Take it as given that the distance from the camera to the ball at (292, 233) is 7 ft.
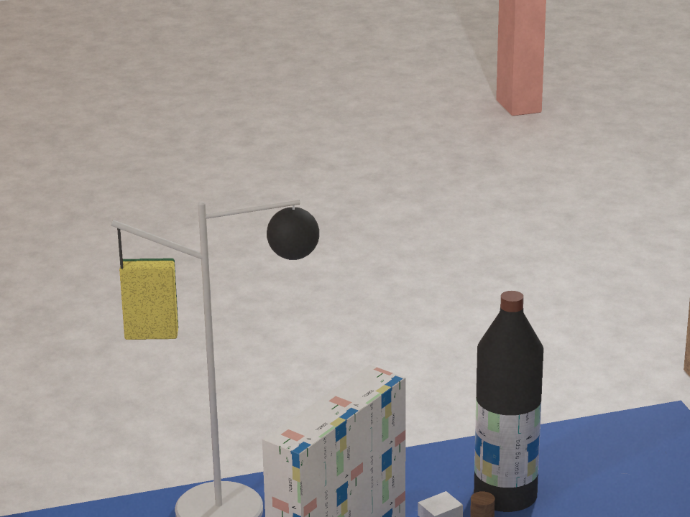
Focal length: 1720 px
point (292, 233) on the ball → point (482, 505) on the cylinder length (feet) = 1.6
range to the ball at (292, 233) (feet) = 7
